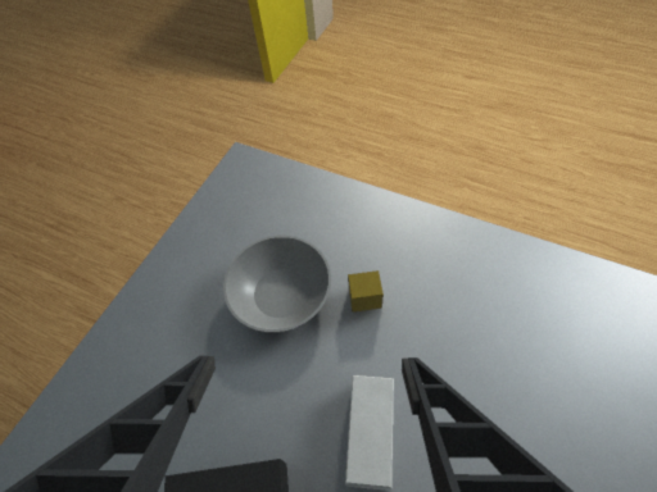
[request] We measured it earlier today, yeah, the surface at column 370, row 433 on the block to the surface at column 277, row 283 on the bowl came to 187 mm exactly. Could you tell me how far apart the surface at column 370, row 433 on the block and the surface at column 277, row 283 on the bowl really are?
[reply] 187 mm
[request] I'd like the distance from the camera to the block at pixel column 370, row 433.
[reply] 380 mm
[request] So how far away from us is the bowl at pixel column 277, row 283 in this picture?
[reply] 493 mm
